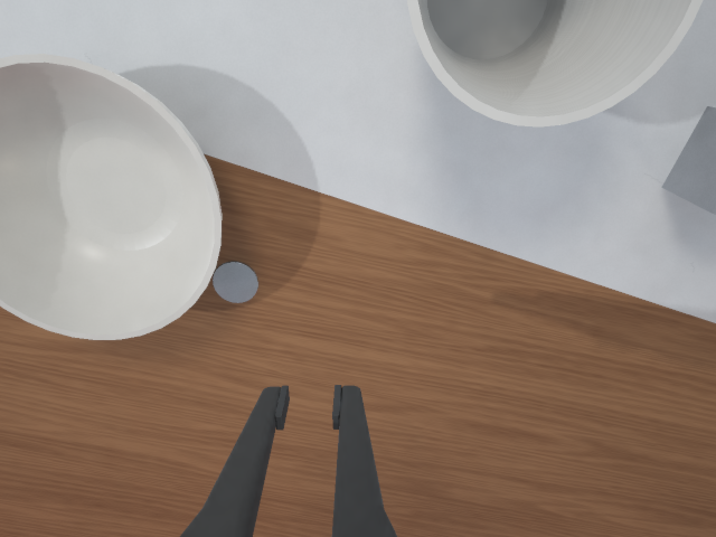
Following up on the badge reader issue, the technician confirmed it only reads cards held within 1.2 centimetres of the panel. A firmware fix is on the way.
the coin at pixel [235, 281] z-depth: 28.1 centimetres.
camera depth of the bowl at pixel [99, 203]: 26.1 centimetres.
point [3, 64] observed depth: 19.5 centimetres.
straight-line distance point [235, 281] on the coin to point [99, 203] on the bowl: 7.9 centimetres.
